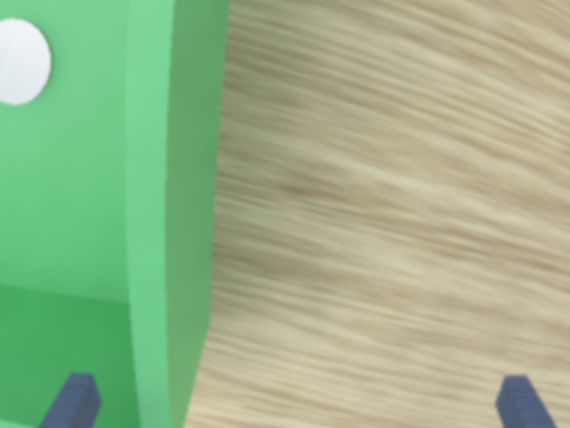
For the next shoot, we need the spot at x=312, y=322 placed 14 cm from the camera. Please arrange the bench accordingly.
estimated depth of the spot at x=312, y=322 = 17 cm.
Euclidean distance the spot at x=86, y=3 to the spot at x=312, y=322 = 12 cm.
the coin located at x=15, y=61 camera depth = 13 cm.
